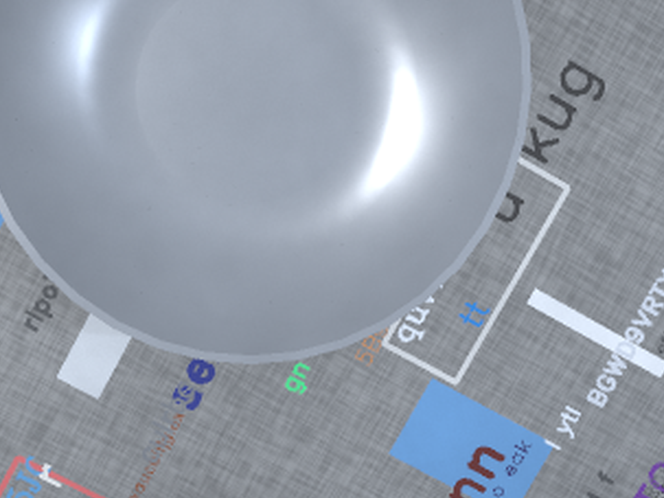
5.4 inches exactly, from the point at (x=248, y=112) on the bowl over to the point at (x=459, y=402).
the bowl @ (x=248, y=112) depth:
14.3 inches
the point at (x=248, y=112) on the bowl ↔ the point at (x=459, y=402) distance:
5.4 inches
